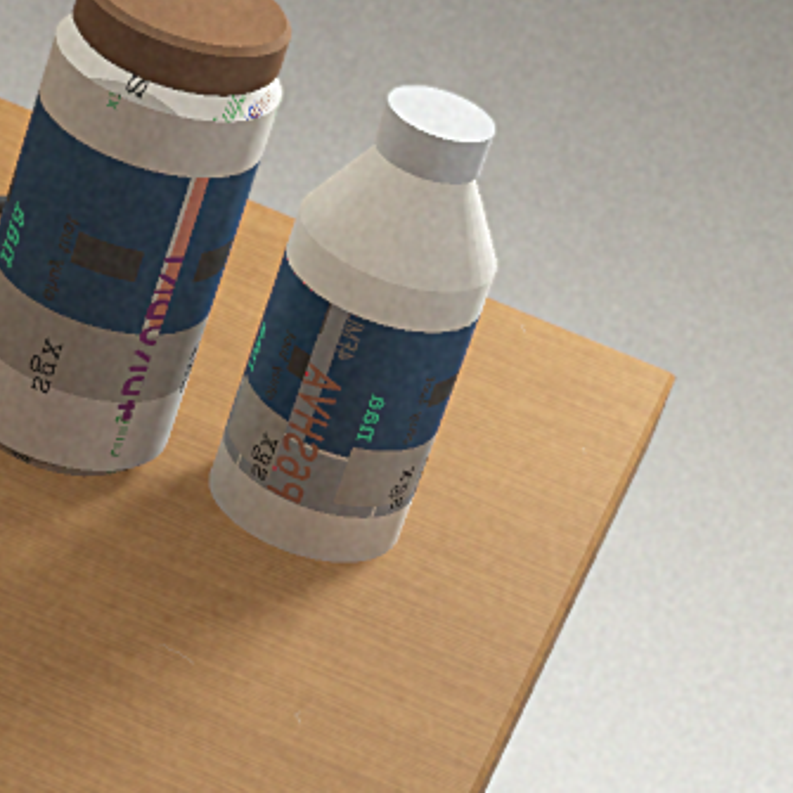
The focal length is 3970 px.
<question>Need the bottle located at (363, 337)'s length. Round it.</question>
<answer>13 centimeters.</answer>
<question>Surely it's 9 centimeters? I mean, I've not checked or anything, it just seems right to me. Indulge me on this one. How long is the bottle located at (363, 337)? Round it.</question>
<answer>13 centimeters.</answer>
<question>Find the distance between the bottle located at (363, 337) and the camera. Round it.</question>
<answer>106 centimeters.</answer>
